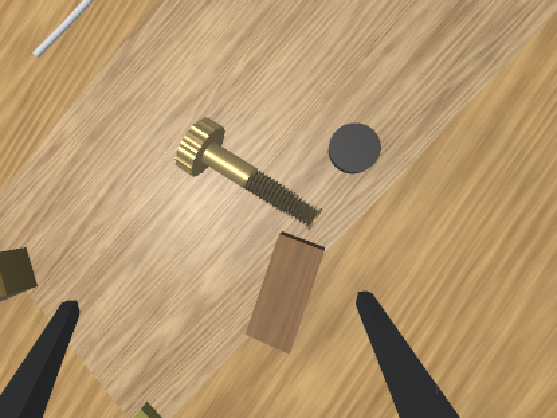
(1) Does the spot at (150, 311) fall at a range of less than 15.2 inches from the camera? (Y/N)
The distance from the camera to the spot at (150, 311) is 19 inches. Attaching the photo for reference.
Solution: N
